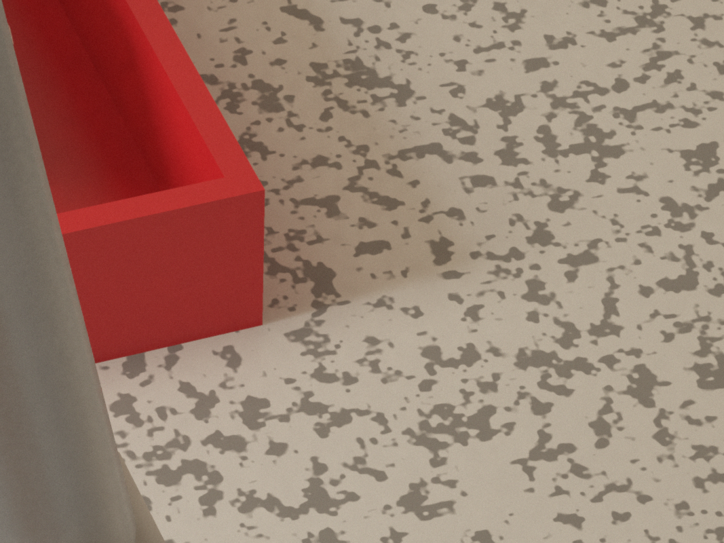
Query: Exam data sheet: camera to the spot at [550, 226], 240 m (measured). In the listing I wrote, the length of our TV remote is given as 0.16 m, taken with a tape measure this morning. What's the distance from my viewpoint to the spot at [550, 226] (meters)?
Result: It looks closer to 1.76 m, so I'd double-check that 240 m.
